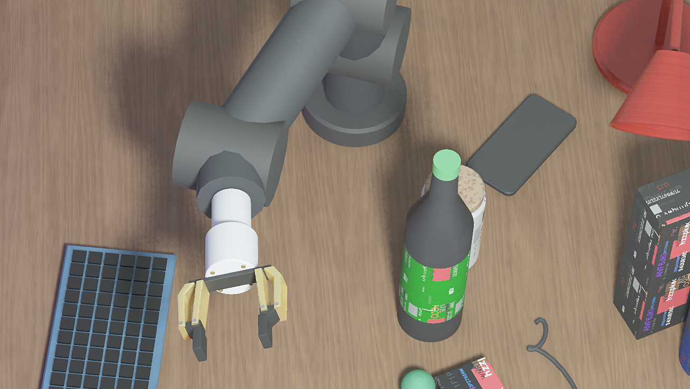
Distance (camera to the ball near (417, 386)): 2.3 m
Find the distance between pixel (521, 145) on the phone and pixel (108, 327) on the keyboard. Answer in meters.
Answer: From pixel (521, 145) on the phone to pixel (108, 327) on the keyboard it is 0.41 m.
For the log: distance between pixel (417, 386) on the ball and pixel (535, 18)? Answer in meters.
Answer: From pixel (417, 386) on the ball to pixel (535, 18) it is 0.44 m.
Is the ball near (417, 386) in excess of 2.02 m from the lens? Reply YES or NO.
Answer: YES
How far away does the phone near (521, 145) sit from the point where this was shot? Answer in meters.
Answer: The phone near (521, 145) is at a depth of 2.48 m.
